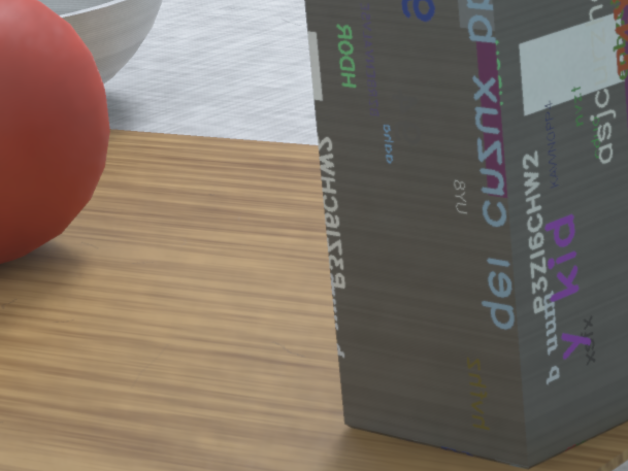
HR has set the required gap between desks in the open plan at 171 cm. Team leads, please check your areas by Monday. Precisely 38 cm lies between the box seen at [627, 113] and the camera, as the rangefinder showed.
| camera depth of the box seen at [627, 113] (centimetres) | 38 |
